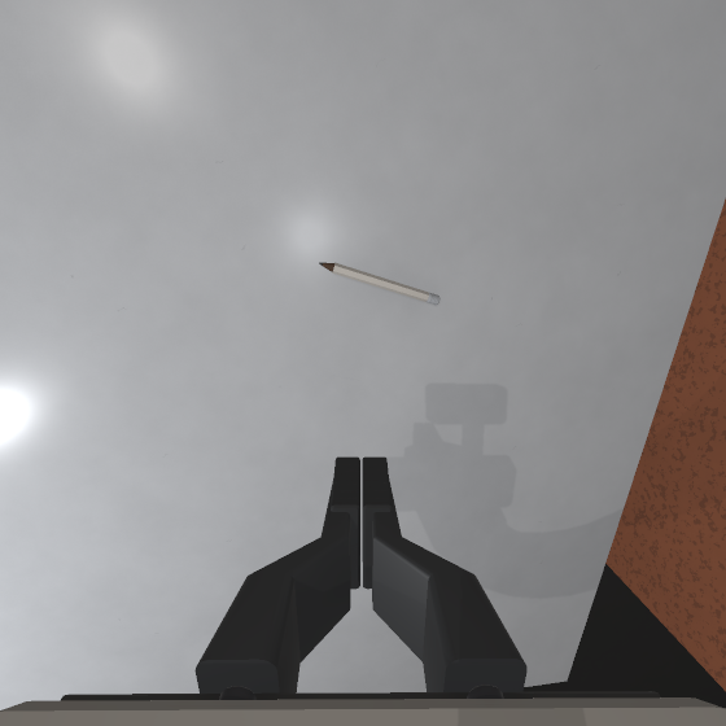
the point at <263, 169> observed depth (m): 0.285
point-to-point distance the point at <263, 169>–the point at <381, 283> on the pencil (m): 0.114
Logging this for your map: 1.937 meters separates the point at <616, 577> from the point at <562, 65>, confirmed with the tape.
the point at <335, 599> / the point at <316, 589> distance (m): 0.009
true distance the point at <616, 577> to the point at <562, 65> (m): 1.937
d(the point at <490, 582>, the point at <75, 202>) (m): 0.525
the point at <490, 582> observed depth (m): 0.469
